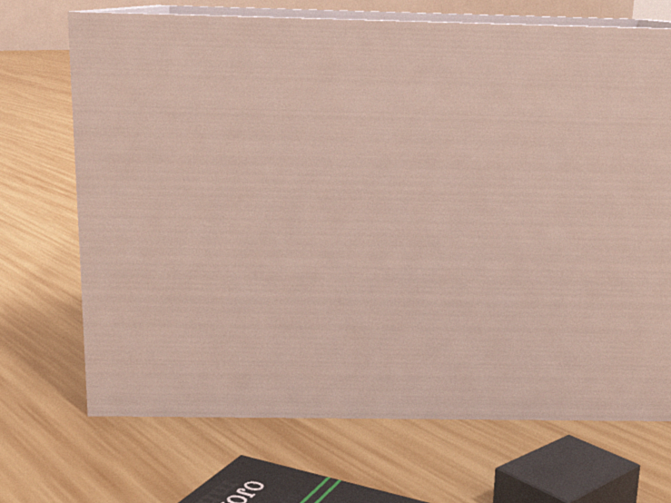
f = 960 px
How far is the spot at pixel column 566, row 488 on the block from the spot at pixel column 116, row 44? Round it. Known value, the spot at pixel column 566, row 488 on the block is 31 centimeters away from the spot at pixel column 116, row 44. 31 centimeters.
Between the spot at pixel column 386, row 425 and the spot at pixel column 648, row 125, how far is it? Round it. 22 centimeters.
